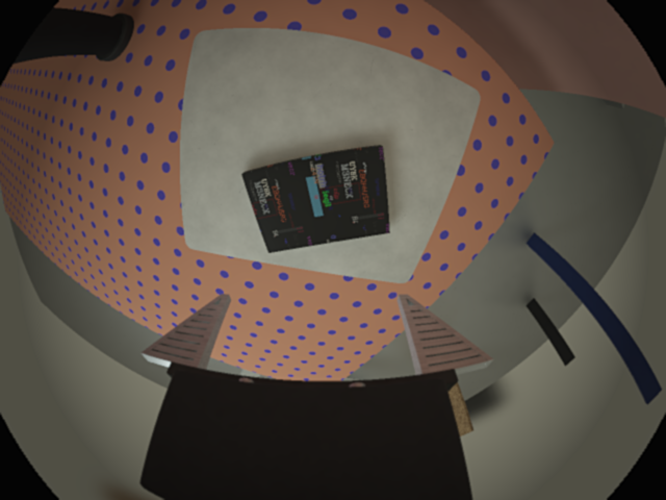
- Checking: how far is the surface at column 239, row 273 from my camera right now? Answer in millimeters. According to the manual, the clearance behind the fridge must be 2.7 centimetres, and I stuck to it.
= 398
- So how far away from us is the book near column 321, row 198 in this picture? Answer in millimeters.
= 313
